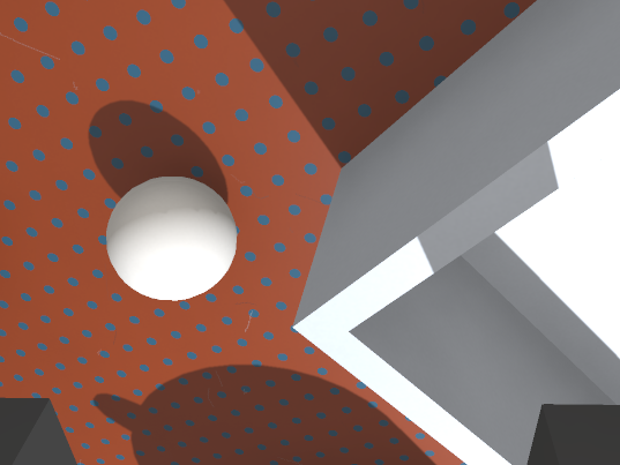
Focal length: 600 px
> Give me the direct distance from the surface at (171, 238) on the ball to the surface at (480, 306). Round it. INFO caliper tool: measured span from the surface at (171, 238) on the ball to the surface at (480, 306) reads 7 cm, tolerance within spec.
7 cm
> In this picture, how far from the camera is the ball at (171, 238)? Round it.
13 cm
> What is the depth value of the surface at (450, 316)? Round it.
12 cm
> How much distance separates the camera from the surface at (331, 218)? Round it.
12 cm
